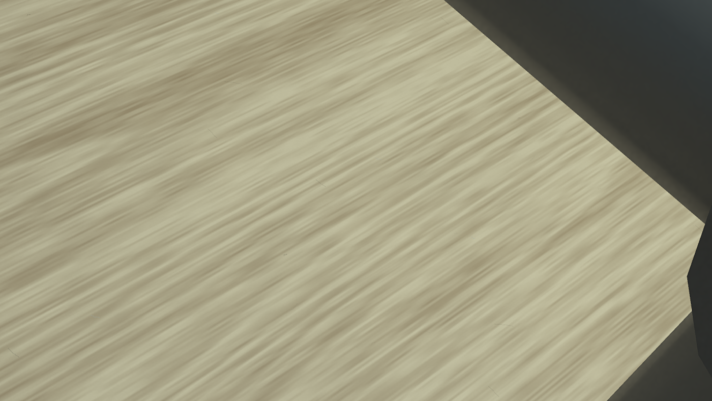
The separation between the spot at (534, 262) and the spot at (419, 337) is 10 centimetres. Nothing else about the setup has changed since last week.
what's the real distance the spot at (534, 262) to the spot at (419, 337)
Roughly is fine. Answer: Based on your figure, 10 centimetres.
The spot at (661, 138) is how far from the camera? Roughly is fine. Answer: That's 34 centimetres.
